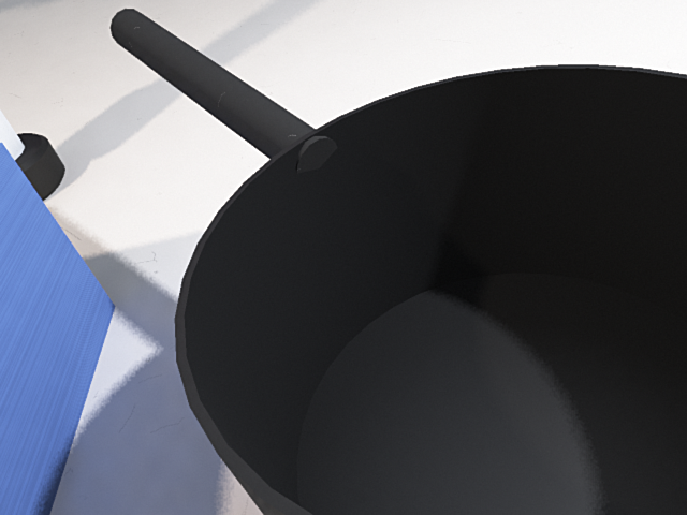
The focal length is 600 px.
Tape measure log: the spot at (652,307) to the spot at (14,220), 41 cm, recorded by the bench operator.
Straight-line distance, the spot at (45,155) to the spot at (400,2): 52.9 cm.
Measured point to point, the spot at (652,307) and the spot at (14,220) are 41 cm apart.
